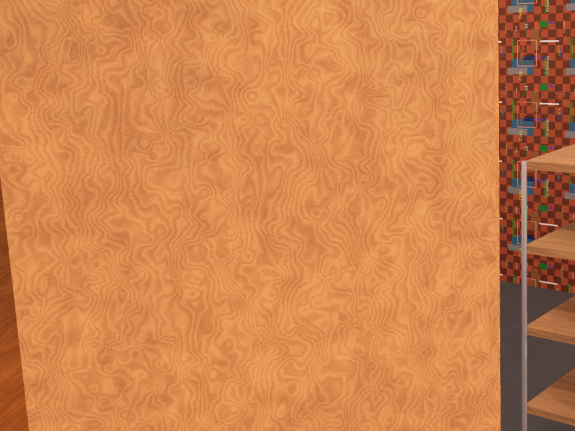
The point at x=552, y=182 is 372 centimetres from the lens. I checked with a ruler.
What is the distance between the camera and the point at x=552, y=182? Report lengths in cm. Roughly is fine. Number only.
372
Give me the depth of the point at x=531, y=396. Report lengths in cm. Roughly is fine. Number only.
284
